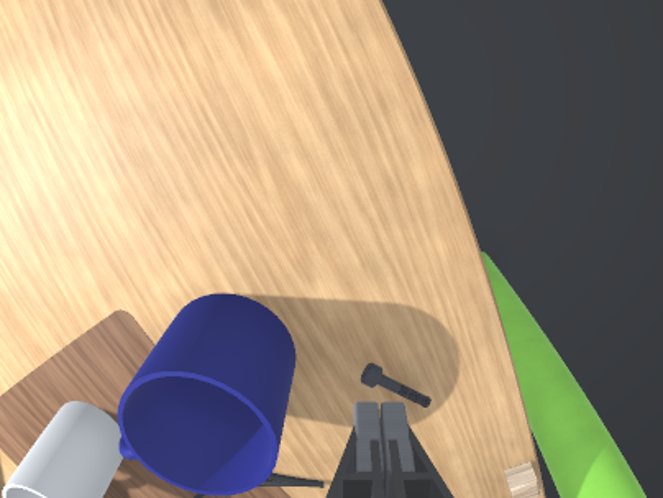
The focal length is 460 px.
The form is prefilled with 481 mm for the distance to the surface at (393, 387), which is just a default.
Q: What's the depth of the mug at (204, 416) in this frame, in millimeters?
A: 284
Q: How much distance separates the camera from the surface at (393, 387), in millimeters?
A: 284
